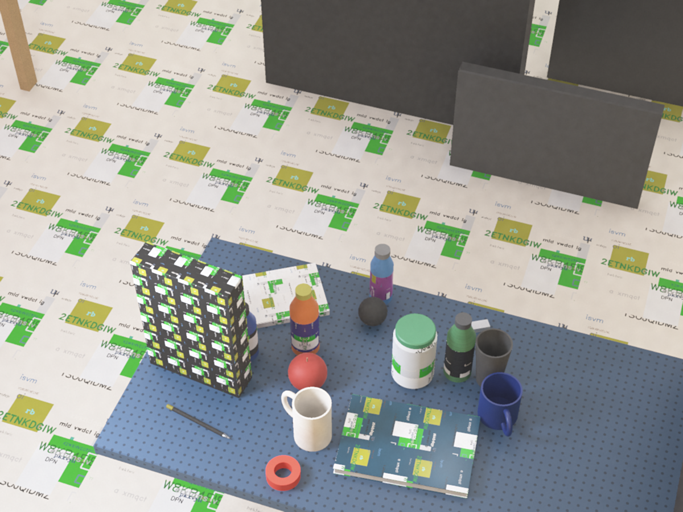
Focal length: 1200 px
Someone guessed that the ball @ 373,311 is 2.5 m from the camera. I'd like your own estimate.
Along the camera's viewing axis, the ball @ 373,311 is 2.3 m out.
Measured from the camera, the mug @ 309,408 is 2.2 m away.
